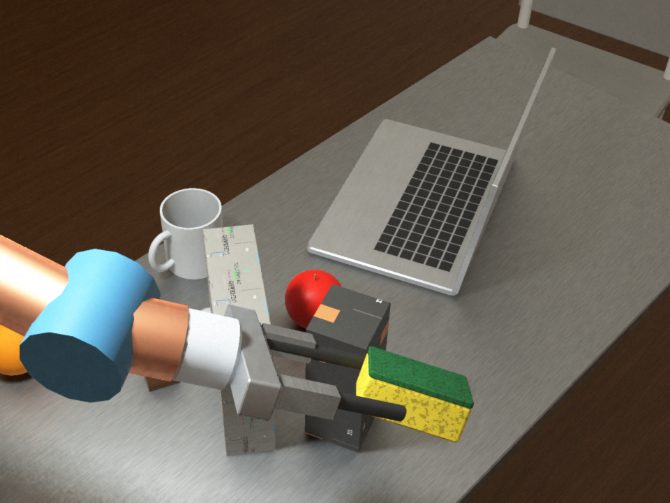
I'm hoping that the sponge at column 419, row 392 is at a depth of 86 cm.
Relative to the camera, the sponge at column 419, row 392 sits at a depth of 82.3 cm.
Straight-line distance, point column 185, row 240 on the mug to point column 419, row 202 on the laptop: 36.2 cm.
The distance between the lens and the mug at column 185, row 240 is 126.7 cm.
